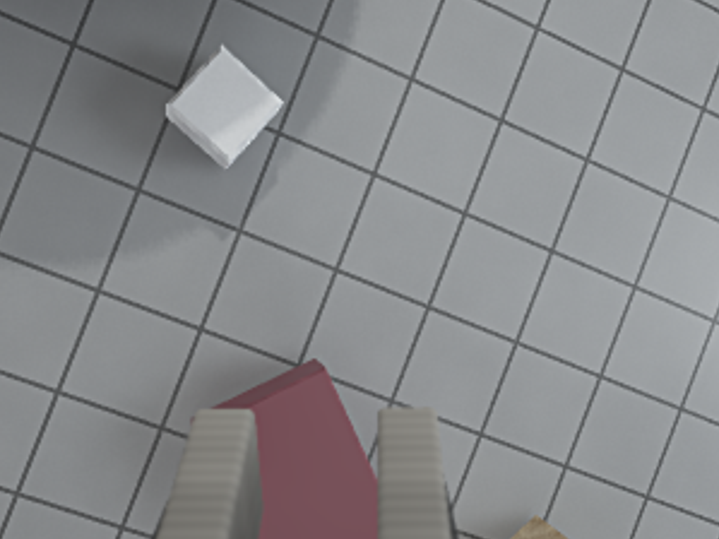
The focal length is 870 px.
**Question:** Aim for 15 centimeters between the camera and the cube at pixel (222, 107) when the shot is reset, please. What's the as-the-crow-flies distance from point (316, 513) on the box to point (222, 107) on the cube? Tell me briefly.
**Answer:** 11.5 centimeters or so.

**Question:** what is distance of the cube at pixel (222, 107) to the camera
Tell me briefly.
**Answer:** 23.5 centimeters.

